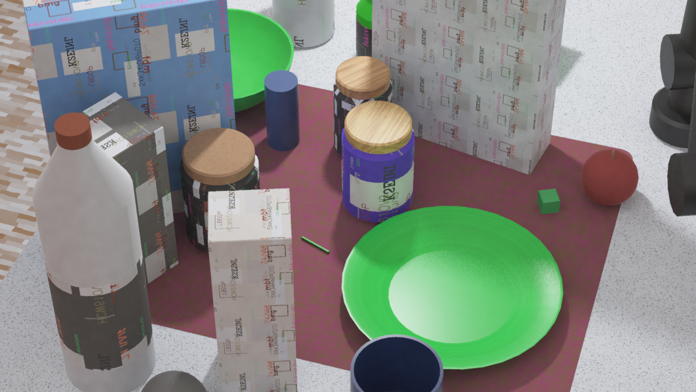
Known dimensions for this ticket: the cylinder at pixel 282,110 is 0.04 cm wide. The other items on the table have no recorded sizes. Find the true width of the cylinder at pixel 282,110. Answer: It looks closer to 0.04m, so I'd double-check that 0.04 cm.
